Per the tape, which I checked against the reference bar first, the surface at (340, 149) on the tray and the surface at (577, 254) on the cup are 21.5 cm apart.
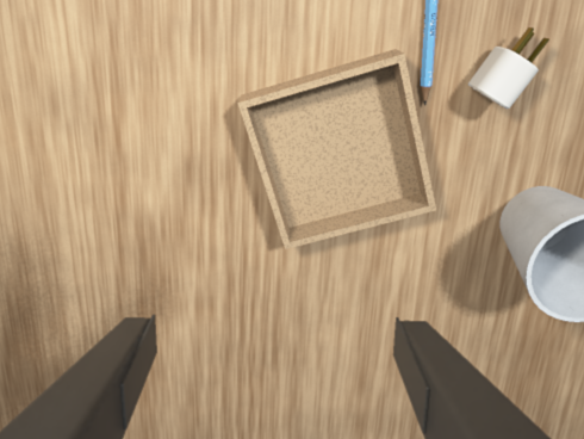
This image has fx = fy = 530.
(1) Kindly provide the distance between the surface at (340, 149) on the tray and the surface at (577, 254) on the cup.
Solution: It comes to 21.5 cm.
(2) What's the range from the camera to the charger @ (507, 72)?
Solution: It's 38 cm away.
